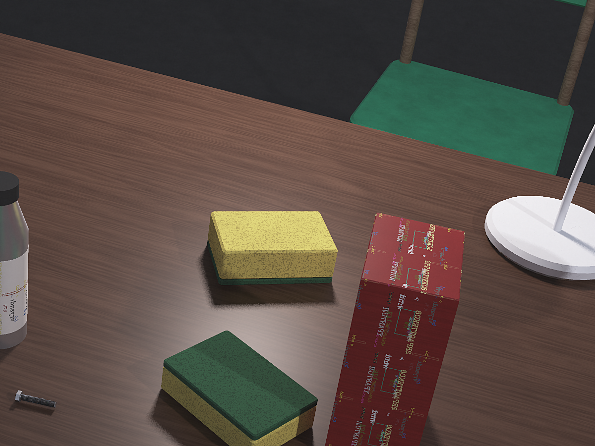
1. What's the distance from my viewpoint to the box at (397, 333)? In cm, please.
74.2 cm
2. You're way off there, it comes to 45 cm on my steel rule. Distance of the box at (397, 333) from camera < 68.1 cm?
yep
